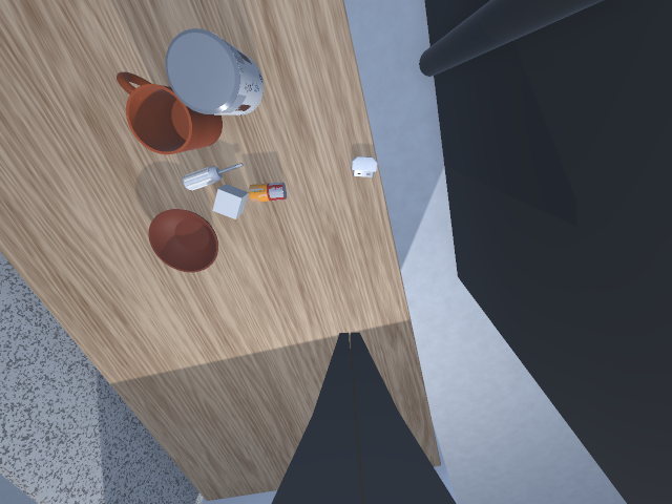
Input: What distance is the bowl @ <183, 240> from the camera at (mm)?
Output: It's about 480 millimeters away.
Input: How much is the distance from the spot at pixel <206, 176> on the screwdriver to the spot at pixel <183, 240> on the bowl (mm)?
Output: It's about 126 millimeters.
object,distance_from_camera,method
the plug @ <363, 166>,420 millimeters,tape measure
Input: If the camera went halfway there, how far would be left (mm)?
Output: That comes to 210 millimeters.
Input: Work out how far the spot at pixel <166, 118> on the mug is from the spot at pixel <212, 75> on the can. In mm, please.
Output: I get 144 millimeters.
